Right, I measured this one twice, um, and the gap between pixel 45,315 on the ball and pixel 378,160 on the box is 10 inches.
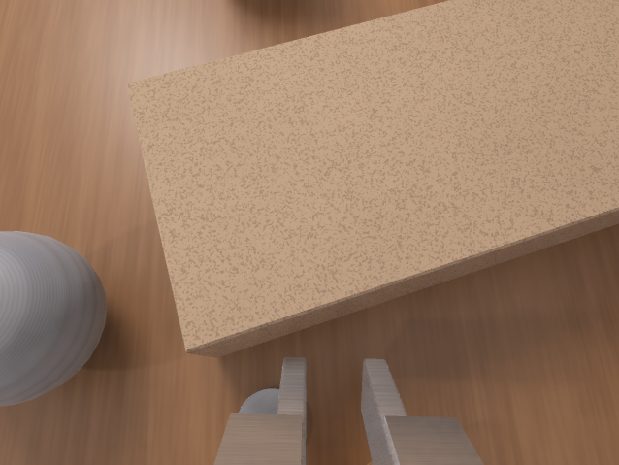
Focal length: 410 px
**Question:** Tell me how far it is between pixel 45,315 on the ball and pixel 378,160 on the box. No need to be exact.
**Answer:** 10 inches

